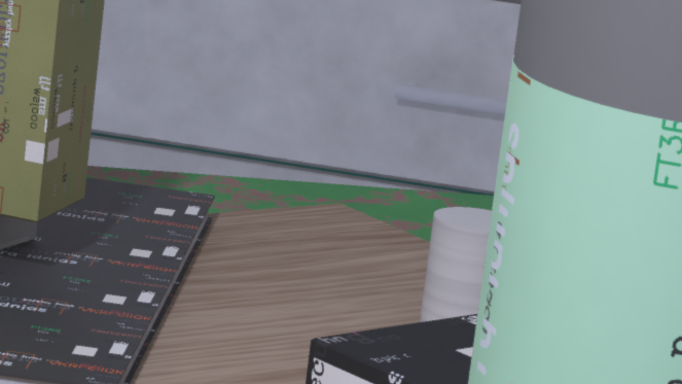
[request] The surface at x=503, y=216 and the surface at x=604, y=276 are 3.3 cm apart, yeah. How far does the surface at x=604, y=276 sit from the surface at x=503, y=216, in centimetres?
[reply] 3.3 cm
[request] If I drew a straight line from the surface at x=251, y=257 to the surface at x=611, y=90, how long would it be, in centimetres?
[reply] 43.6 cm
